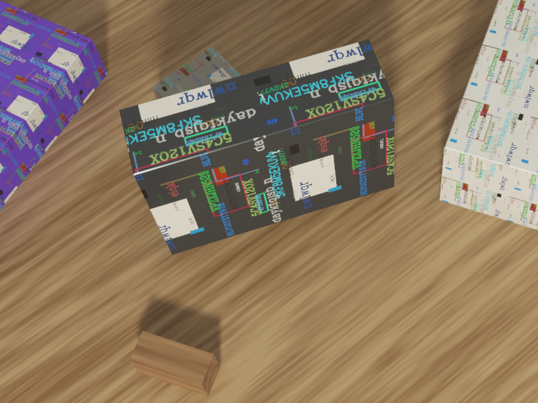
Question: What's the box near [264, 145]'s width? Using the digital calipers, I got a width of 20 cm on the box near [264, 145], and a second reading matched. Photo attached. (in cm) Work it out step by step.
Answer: Actual size: about 20.0 cm (your figure)
There's nothing to calculate: the width is 20.0 cm.
